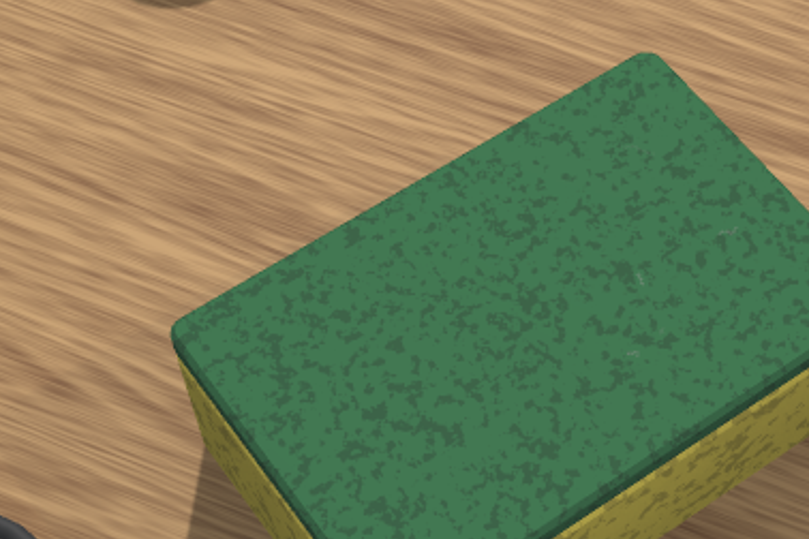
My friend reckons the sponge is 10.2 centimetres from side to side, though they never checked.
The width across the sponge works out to 7.4 centimetres.
